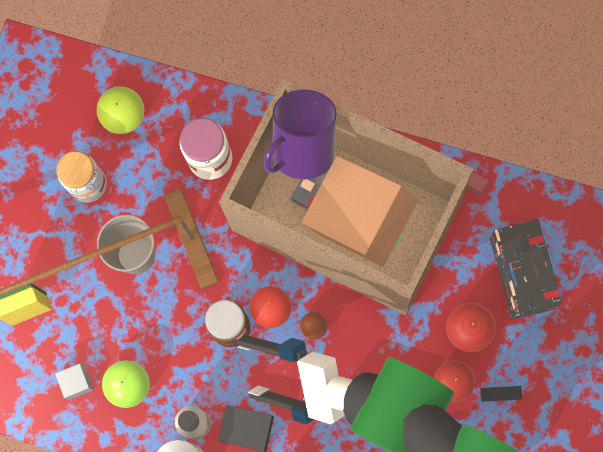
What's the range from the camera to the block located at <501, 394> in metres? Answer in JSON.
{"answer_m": 2.14}

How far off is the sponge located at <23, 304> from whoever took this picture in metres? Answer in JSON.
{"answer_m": 2.06}

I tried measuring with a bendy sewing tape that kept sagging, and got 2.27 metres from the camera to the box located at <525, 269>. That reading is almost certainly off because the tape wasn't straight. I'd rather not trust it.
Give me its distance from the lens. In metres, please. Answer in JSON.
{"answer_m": 2.11}

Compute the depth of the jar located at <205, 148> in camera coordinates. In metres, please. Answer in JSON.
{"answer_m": 2.11}

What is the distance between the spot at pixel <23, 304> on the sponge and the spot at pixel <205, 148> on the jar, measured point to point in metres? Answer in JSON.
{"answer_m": 0.35}

